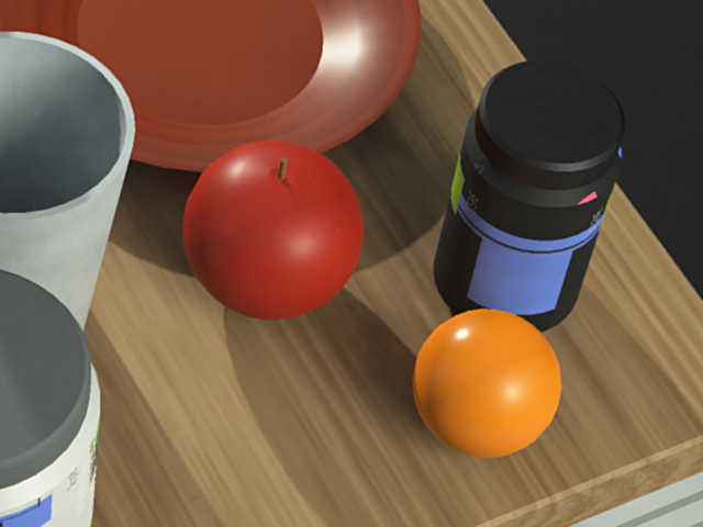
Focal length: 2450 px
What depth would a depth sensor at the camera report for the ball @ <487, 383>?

90.9 cm

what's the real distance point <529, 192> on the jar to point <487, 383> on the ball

7.3 cm

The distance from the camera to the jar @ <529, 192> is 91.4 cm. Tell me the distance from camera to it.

91.4 cm

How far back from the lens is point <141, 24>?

106.1 cm

